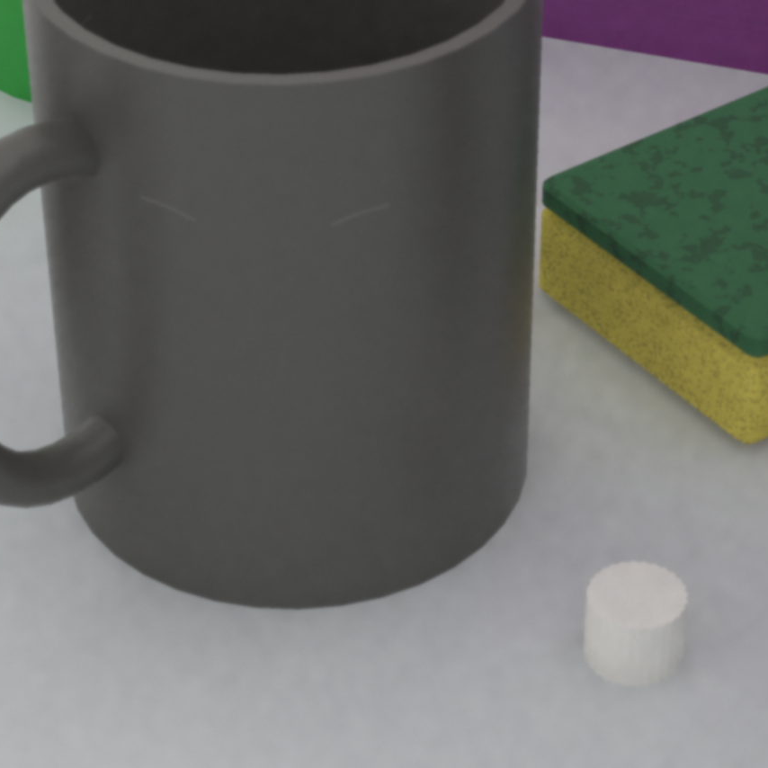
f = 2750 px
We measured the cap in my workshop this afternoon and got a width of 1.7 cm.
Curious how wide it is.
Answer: 1.7 cm
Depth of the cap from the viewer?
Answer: 47.1 cm
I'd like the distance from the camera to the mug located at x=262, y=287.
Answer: 45 cm
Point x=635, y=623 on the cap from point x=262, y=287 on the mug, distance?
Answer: 8.7 cm
